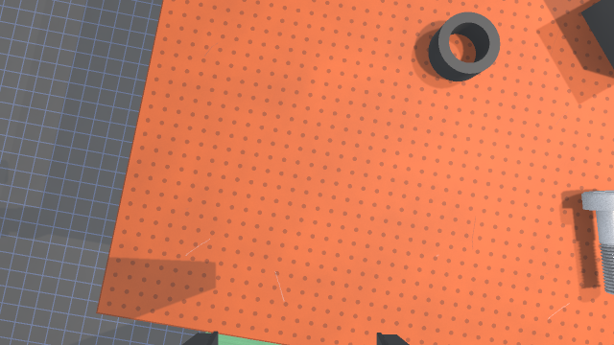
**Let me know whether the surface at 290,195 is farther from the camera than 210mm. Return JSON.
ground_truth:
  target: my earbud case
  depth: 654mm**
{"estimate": true}

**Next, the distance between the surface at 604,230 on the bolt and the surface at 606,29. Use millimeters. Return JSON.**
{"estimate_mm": 162}

